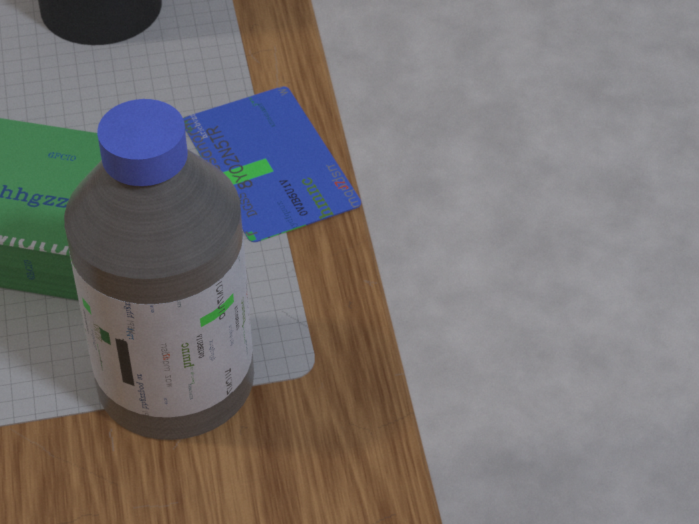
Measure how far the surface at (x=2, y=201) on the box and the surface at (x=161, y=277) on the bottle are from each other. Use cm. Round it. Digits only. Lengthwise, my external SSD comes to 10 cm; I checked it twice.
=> 14
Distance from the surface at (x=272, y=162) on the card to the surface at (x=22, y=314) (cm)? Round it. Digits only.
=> 13
